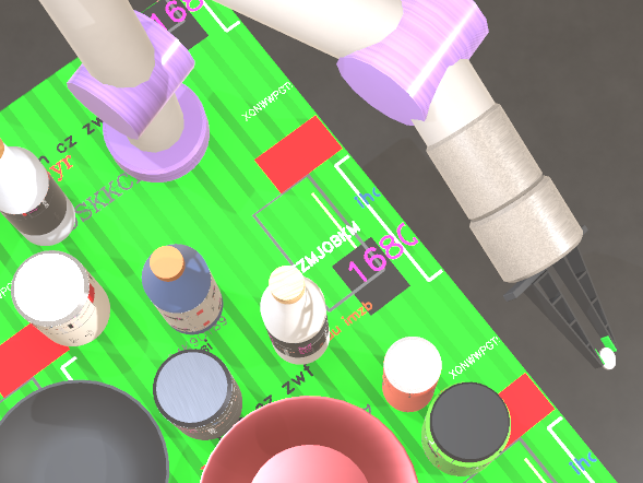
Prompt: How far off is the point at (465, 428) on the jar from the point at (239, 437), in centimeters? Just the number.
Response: 24.2

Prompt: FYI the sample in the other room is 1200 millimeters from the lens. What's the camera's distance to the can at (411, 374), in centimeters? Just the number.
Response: 115.6

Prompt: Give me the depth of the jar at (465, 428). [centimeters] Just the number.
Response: 115

